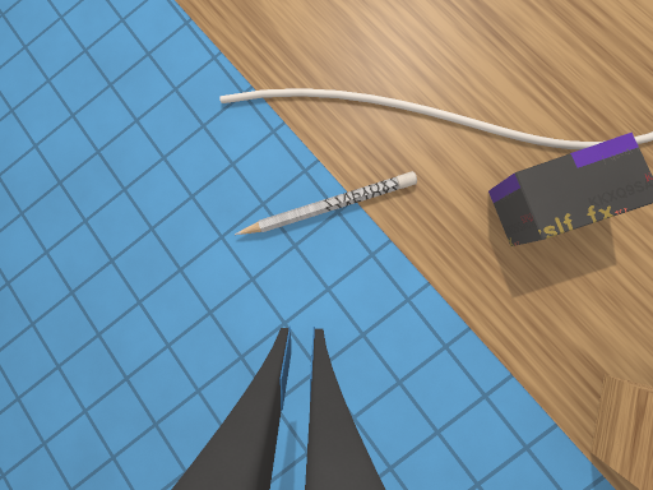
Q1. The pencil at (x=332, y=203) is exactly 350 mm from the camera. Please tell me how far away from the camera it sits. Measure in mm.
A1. 350 mm

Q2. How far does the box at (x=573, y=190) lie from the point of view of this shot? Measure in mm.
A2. 280 mm

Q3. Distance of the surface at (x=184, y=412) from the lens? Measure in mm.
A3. 359 mm

